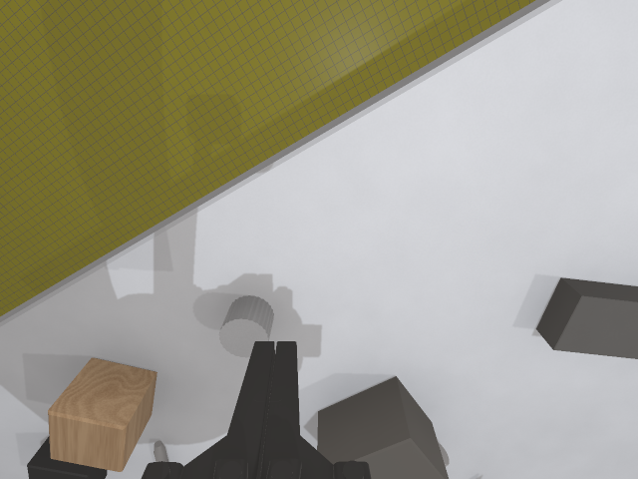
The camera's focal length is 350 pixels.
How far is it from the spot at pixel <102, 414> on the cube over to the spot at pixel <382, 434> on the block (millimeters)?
Looks like 148 mm.
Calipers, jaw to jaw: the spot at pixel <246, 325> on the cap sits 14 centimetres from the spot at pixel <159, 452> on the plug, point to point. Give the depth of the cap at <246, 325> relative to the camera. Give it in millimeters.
Depth: 173 mm.
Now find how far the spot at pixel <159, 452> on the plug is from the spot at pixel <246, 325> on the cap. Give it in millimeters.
I get 140 mm.
